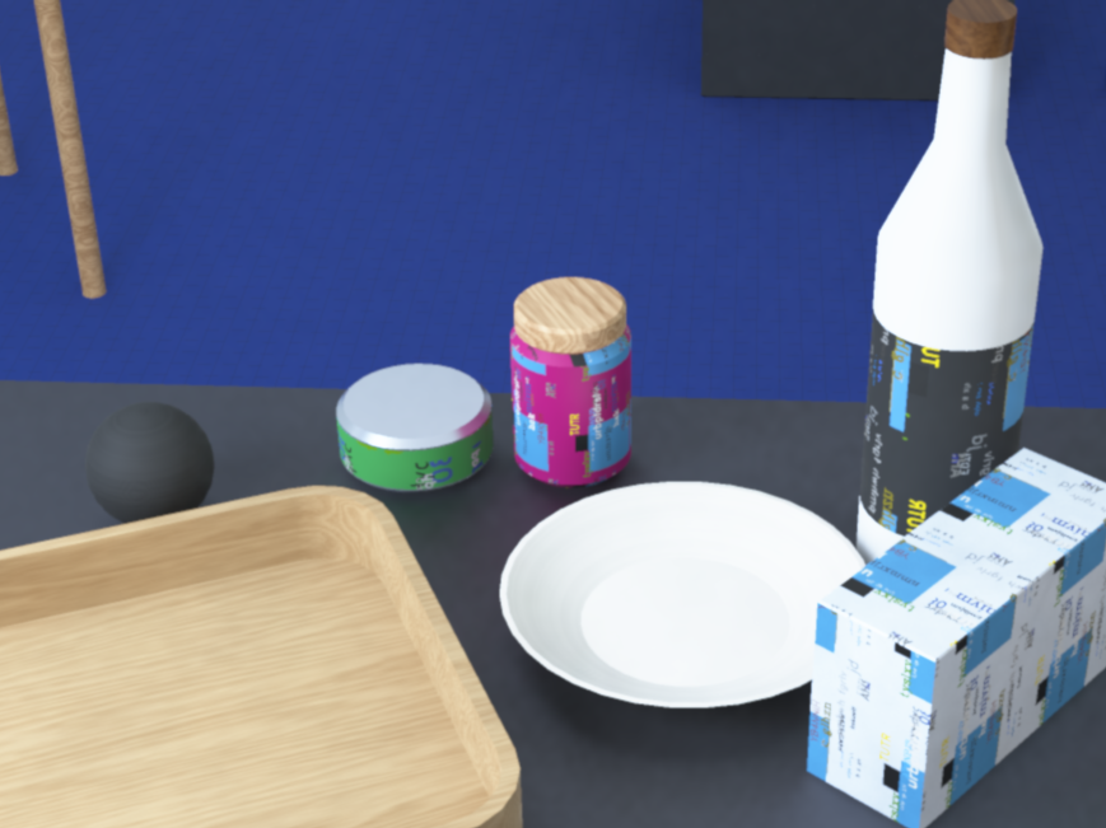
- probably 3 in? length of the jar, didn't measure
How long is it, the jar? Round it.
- The longest visible dimension of the jar is 4 in.
